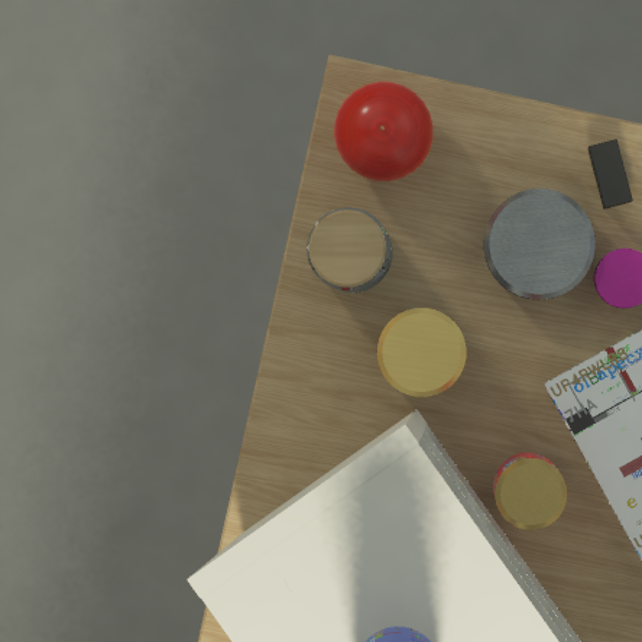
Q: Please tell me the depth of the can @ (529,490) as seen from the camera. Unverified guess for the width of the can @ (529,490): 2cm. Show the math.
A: True span ≈ 5.3 cm
Edges: (493, 491), (566, 491)
Apparent span = 566 − 493 = 73 px
Focal length ≈ 3190 px
Depth = focal length × true span / apparent span = 3190 × 5.3 / 73 = 231.6 cm
